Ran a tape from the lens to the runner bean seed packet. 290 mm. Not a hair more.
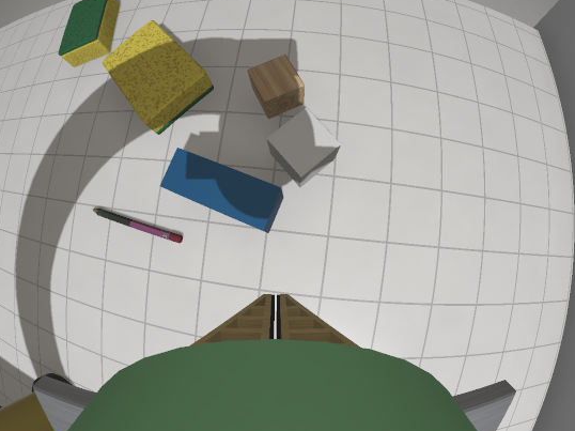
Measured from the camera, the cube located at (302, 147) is 219 mm away.
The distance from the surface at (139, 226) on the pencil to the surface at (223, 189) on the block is 103 mm.
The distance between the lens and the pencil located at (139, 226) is 250 mm.
